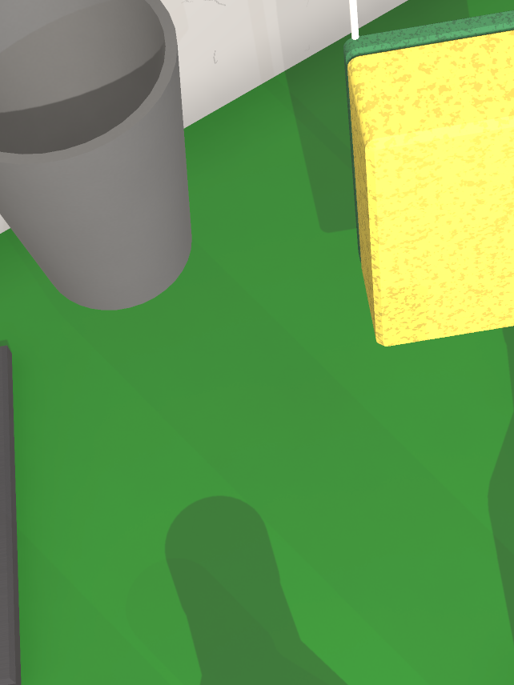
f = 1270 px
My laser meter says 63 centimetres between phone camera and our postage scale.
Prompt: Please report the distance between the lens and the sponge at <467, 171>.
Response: I'd estimate 33 centimetres.

